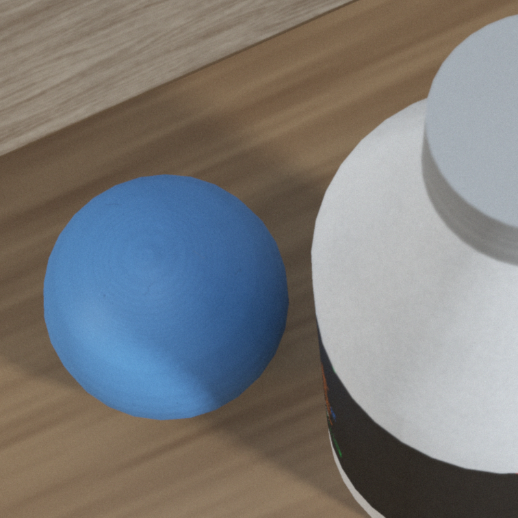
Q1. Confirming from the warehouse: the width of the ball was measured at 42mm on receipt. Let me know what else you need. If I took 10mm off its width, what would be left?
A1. 32mm

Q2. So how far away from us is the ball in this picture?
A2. 217mm

